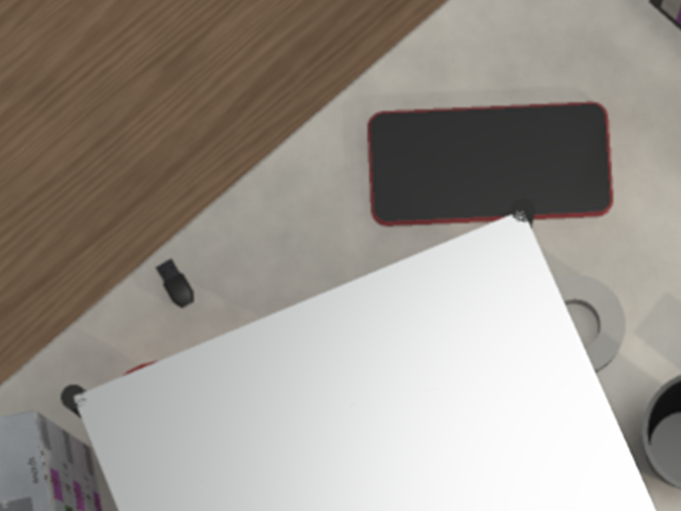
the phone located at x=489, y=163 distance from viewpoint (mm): 1442
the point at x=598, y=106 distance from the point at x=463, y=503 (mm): 616
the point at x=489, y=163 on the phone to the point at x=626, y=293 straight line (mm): 121
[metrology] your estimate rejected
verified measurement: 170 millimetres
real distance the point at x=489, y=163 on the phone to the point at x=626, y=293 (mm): 170
